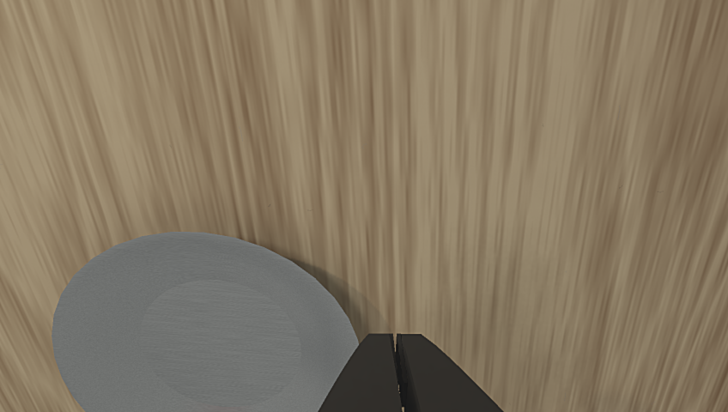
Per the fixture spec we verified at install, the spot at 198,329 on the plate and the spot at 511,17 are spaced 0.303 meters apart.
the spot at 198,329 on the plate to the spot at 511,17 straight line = 0.303 meters
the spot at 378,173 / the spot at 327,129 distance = 0.044 meters
